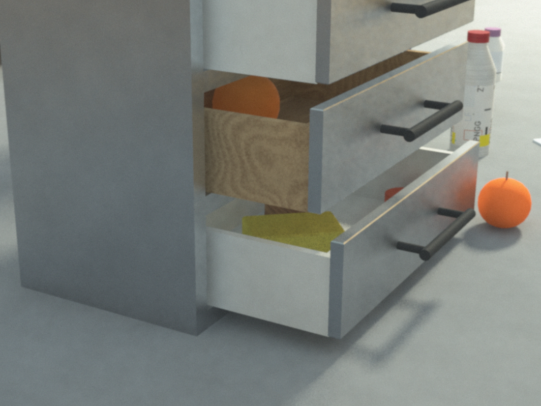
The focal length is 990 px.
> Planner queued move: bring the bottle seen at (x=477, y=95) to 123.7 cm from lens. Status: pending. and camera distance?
134.7 cm
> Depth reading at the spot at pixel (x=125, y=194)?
86.5 cm
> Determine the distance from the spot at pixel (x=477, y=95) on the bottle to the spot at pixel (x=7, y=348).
75.9 cm
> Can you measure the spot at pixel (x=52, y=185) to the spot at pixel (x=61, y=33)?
14.4 cm
